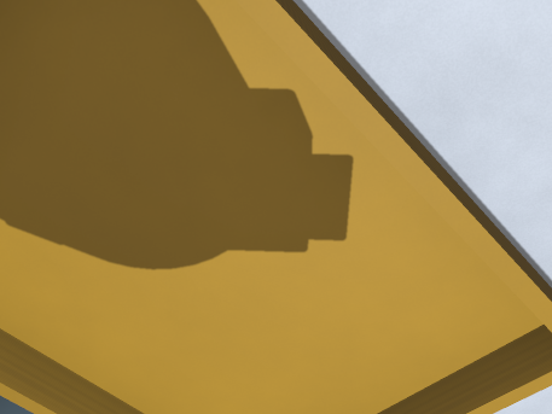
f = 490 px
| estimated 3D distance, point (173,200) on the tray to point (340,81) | 0.082 m. |
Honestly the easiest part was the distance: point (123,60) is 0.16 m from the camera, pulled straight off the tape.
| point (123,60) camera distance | 0.16 m. |
